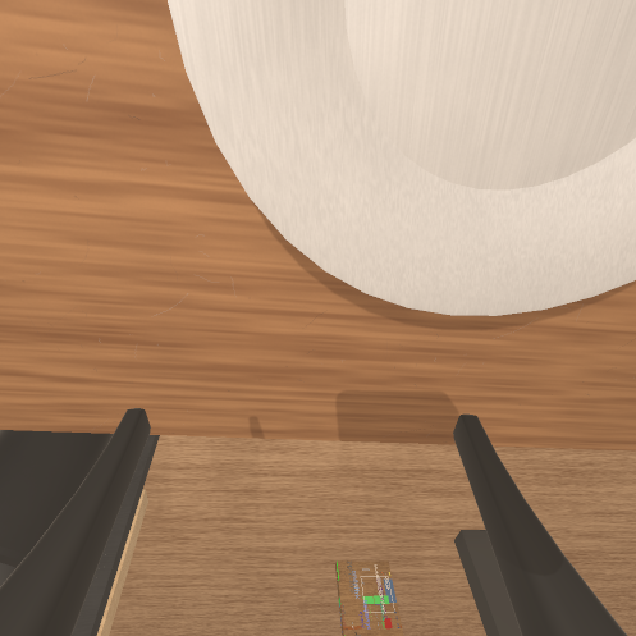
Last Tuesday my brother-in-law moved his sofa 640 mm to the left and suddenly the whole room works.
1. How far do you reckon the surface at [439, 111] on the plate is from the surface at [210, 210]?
Around 88 mm.
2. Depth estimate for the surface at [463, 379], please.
Around 211 mm.
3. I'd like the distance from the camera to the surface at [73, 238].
Around 147 mm.
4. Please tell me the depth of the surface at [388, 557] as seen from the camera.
Around 2348 mm.
